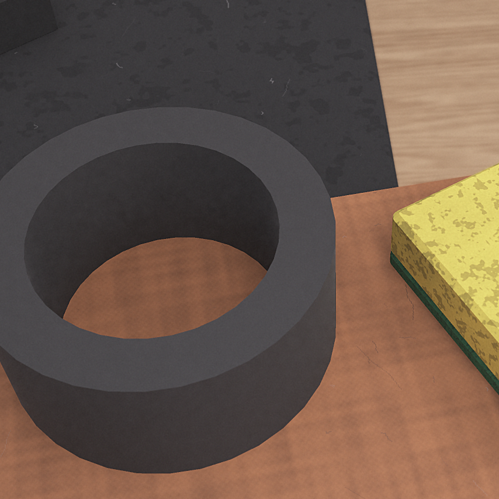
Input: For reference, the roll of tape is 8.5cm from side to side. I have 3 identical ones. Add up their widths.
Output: 25.5cm
